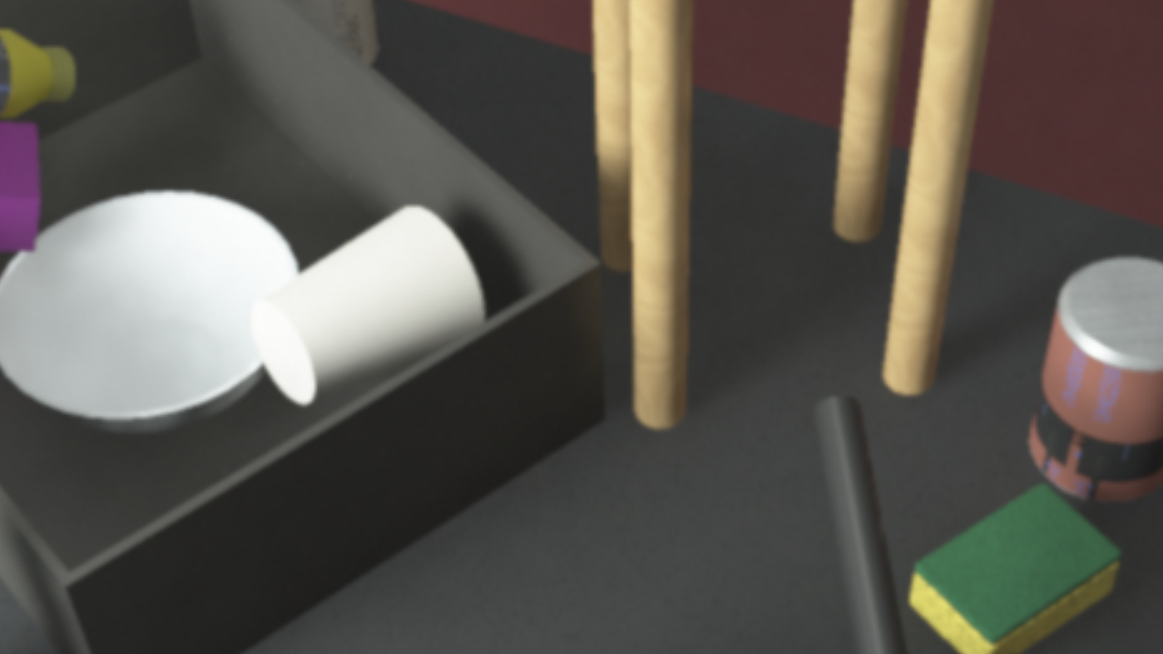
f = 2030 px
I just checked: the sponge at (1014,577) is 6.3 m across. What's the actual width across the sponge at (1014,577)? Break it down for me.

6.3 m can't be right, so I'll go by the picture.
Depth ≈ 98.5 cm
Edge pixels: (978, 521), (1053, 631)
Size in pixels = √((1053 - 978)² + (631 - 521)²) = 133 px
Real size = depth × size in pixels / focal length = 98.5 × 133 / 2030 = 6.5 cm
